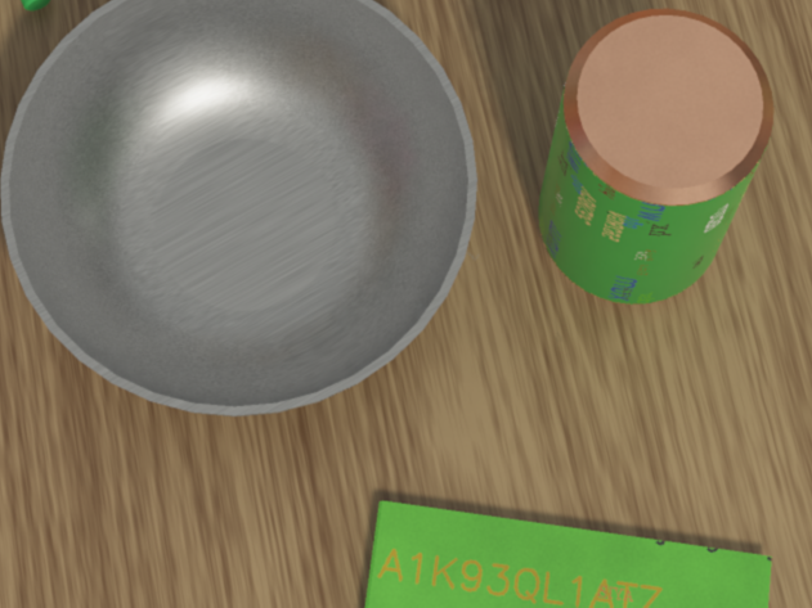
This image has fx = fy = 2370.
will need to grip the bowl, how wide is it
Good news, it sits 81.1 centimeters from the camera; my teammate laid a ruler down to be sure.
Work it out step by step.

Distance from the camera: about 81.1 cm, as given
Opposite edges: (73, 353), (403, 24)
Span in the image = sqrt((403 - 73)^2 + (353 - 24)^2) = 466 px
Real span = distance from the camera * span in the image / focal length = 81.1 * 466 / 2370 = 15.9 cm
